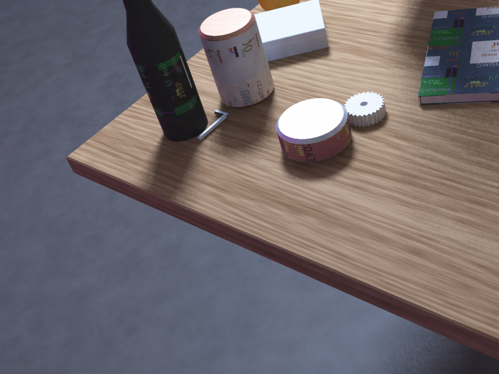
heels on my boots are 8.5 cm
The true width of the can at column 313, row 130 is 8.2 cm.
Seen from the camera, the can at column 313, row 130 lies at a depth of 84.4 cm.
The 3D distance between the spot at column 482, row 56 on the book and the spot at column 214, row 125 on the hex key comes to 34.3 cm.
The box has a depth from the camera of 103.7 cm.
